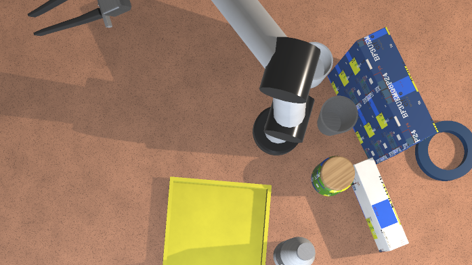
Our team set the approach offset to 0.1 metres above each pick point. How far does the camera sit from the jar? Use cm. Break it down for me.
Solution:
Actual span: about 6.6 cm
Edges: (324, 160), (341, 191)
Span in the image = sqrt((341 - 324)^2 + (191 - 160)^2) = 35 px
Focal length: about 1080 px
Depth = focal length * actual span / span in the image = 1080 * 6.6 / 35 = 203.7 cm
